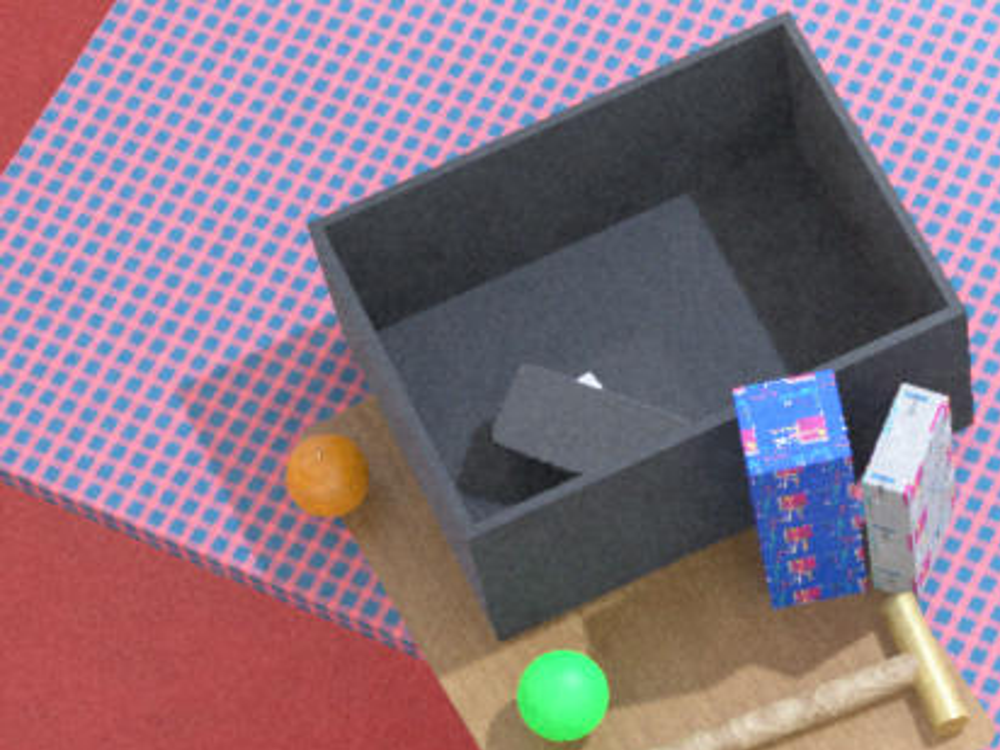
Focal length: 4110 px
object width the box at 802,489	0.07 meters
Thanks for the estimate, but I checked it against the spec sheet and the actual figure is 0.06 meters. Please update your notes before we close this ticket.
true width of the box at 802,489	0.06 meters
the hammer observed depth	2.43 meters
